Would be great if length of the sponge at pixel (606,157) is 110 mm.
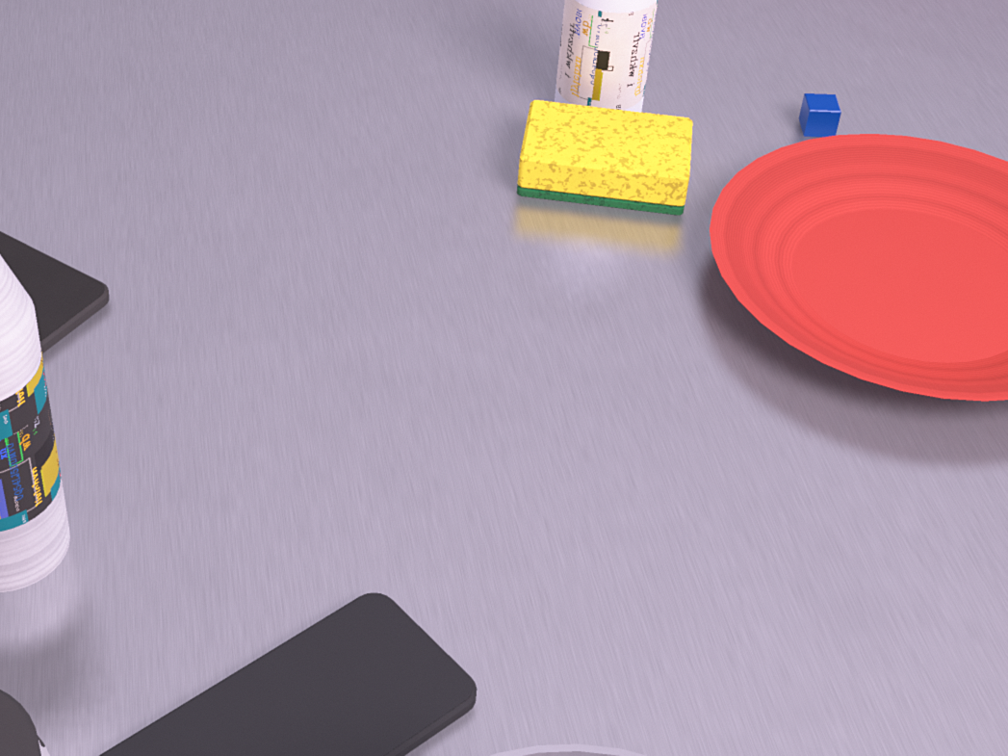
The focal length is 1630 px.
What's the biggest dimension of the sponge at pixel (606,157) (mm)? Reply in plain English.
Estimated 100 mm.
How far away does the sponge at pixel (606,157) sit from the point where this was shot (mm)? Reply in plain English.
The camera is 968 mm from the sponge at pixel (606,157).
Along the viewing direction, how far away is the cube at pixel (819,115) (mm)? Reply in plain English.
It's about 1033 mm away.
